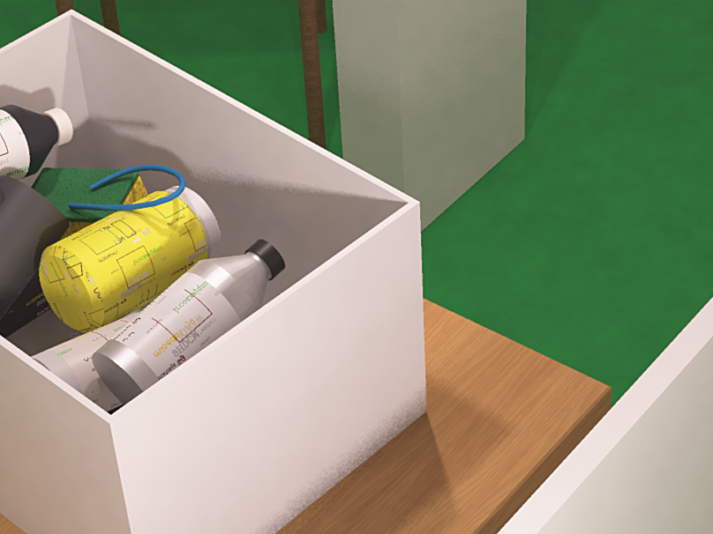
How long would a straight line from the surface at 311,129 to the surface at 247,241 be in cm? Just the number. 154
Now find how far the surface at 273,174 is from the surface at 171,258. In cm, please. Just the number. 11
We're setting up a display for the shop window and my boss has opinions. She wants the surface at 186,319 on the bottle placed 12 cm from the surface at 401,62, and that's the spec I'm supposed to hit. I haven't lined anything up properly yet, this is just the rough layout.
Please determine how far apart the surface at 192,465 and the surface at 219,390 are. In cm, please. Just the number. 6
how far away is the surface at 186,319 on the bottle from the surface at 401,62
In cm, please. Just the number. 143
